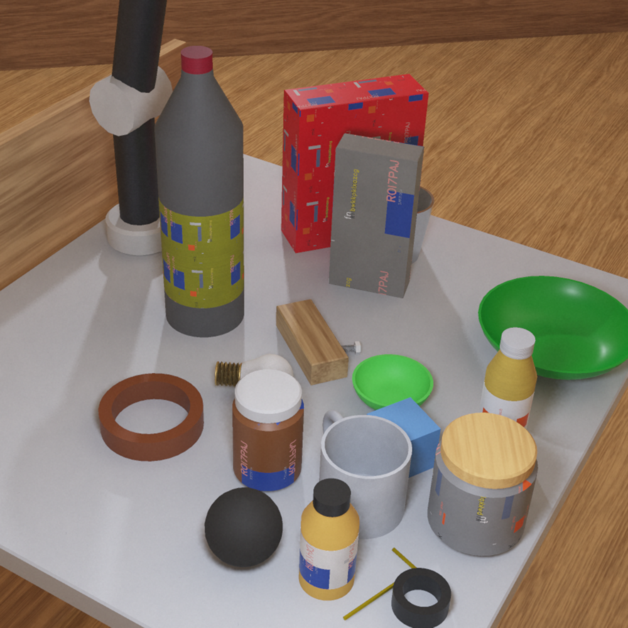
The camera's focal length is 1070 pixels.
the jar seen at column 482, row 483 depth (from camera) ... 34.7 inches
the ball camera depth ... 34.5 inches
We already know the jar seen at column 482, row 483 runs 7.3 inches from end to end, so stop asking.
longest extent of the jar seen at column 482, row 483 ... 7.3 inches
